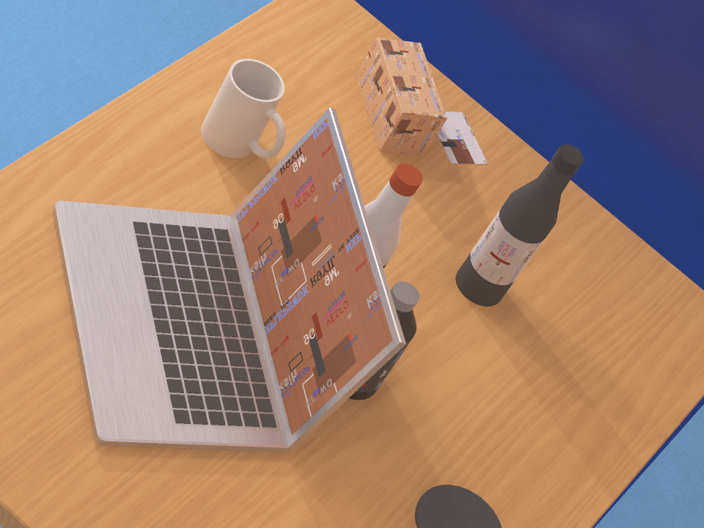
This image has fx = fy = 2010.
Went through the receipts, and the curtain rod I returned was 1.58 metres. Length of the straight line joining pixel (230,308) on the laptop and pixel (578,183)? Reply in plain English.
The direct distance between pixel (230,308) on the laptop and pixel (578,183) works out to 0.69 metres.
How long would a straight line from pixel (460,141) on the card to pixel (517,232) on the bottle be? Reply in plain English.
The distance from pixel (460,141) on the card to pixel (517,232) on the bottle is 0.29 metres.
